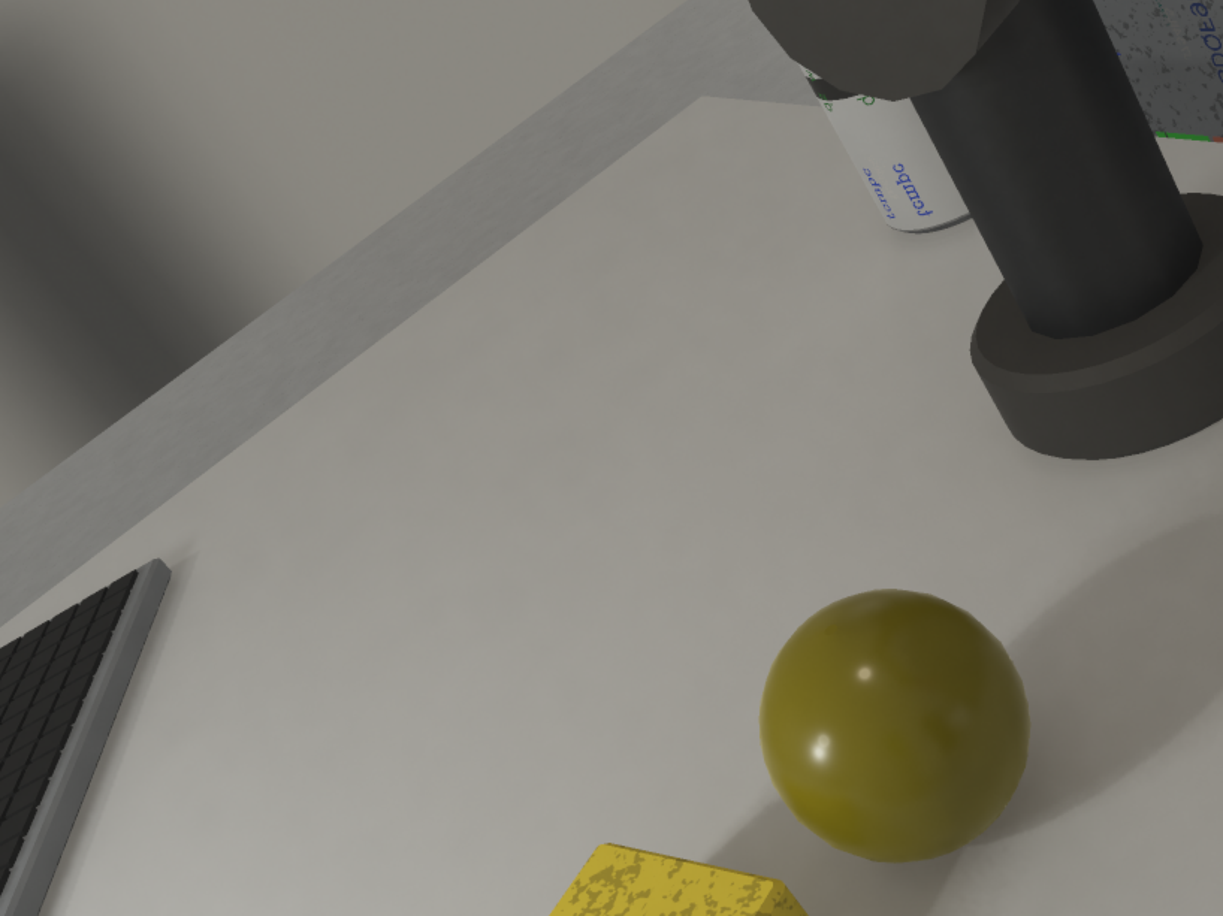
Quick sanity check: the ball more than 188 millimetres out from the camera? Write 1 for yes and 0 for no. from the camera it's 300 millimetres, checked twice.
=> 1
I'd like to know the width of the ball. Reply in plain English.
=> 54 millimetres
